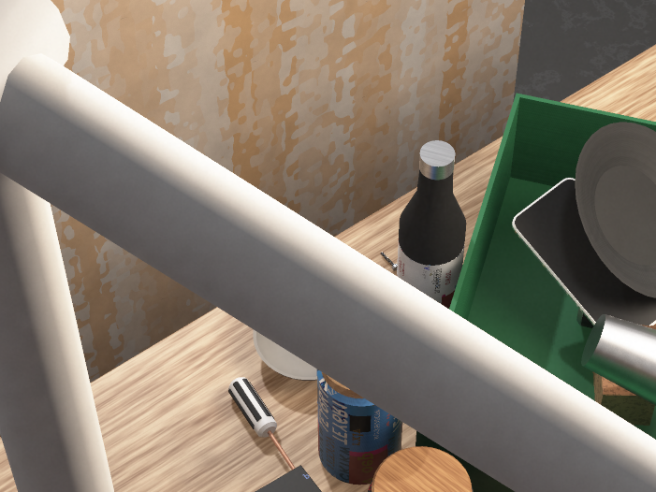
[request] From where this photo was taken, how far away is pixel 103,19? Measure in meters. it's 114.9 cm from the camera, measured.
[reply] 1.149 m.
